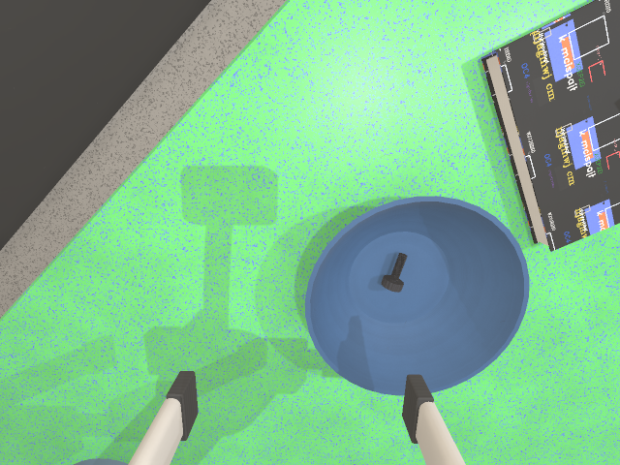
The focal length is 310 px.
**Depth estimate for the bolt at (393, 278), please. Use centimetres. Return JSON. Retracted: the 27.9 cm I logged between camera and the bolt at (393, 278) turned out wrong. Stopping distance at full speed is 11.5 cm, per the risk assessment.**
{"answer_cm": 21.1}

